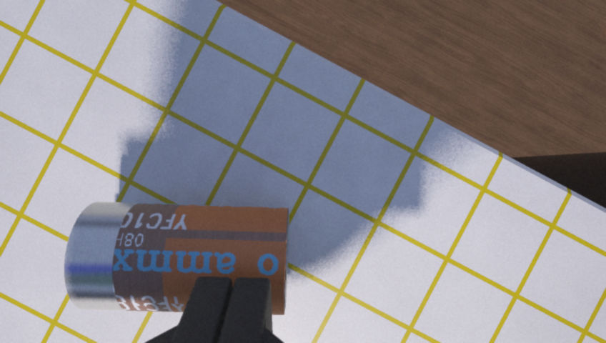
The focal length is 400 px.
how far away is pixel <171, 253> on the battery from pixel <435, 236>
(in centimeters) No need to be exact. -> 9
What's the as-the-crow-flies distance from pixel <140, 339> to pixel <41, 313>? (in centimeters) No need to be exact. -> 4
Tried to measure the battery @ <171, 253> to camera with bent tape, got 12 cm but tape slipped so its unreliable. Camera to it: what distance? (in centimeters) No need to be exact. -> 11
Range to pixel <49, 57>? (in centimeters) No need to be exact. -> 14
